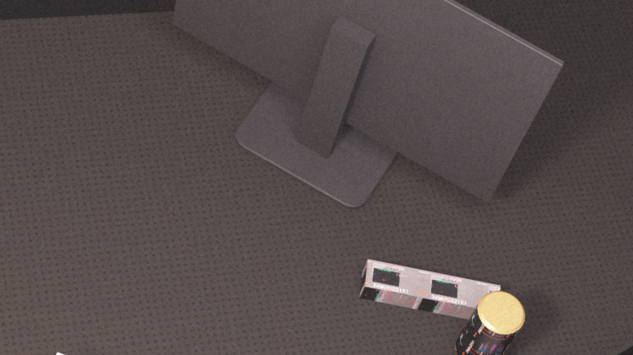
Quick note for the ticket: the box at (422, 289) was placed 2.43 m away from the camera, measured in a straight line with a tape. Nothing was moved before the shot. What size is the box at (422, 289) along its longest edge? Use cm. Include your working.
Distance from the camera = 243.0 cm, as given
Edges: (362, 278), (479, 301)
Size in pixels = sqrt((479 - 362)**2 + (301 - 278)**2) = 119 px
Focal length ~ 1520 px
Real size = distance from the camera * size in pixels / focal length = 243.0 * 119 / 1520 = 19.0 cm
